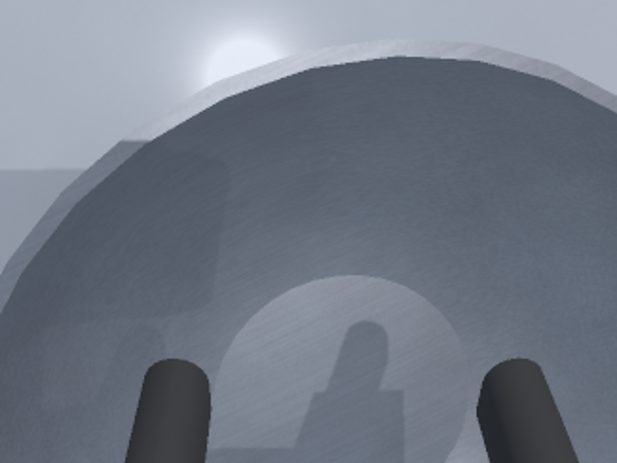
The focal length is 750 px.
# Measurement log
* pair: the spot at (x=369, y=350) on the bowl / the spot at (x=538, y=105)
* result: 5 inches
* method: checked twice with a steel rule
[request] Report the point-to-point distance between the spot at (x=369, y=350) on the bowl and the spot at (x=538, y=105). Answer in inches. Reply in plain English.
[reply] The vector from the spot at (x=369, y=350) on the bowl to the spot at (x=538, y=105) has a length of 5 inches.
